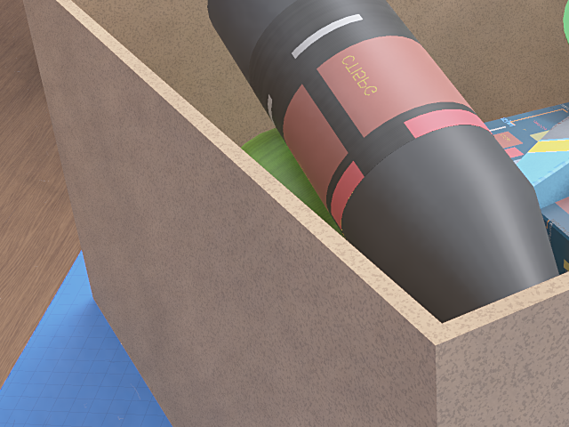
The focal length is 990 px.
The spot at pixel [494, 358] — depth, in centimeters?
18 cm
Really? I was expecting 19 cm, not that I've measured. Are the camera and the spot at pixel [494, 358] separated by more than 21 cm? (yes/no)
no
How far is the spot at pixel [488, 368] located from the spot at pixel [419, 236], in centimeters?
12 cm
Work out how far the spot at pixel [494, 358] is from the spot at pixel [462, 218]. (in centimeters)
12 cm
